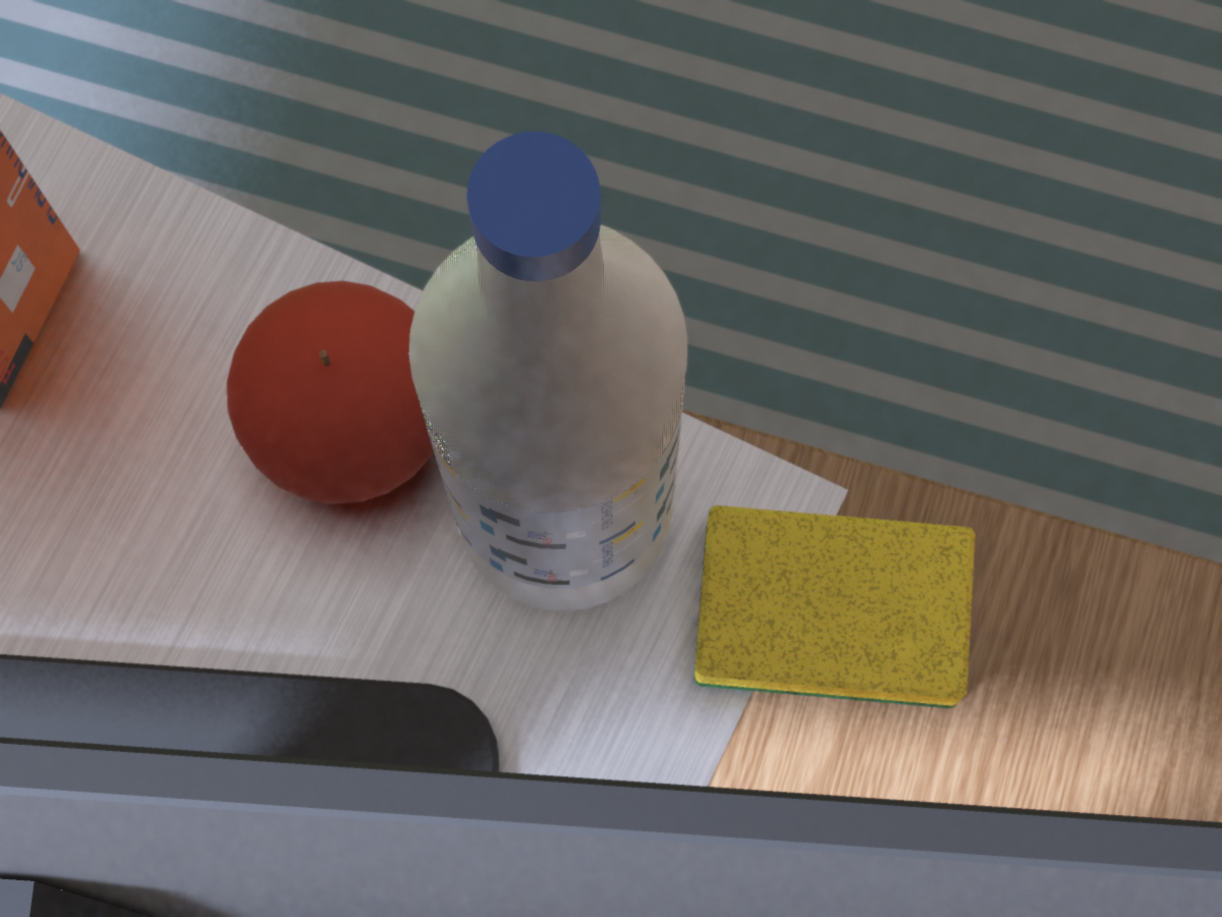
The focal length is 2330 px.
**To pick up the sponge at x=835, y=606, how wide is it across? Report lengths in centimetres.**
6.1

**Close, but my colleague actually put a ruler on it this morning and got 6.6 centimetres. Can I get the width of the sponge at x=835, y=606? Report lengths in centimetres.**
6.6

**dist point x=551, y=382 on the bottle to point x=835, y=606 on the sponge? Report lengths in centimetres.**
23.8

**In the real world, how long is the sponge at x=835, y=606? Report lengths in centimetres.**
9.8

